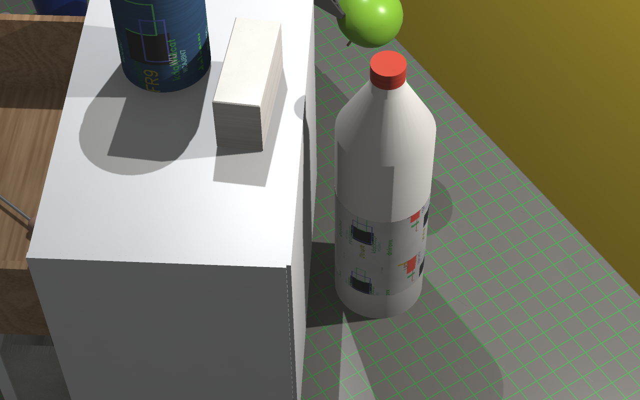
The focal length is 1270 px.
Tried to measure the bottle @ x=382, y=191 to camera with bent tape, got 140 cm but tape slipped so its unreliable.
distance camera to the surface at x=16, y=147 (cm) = 122
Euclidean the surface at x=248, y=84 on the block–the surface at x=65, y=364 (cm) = 30
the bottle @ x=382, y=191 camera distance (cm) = 110
